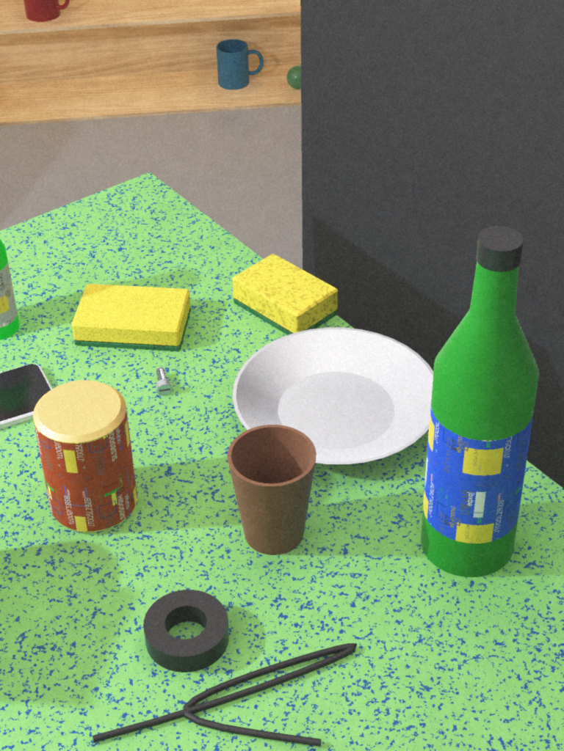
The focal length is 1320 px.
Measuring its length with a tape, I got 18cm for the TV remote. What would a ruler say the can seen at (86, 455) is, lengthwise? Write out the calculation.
Distance from the camera: about 107.8 cm
Endpoints: (75, 381), (96, 531)
Size in the image = sqrt((96 - 75)^2 + (531 - 381)^2) = 151 px
Physical size = distance from the camera * size in the image / focal length = 107.8 * 151 / 1320 = 12.3 cm
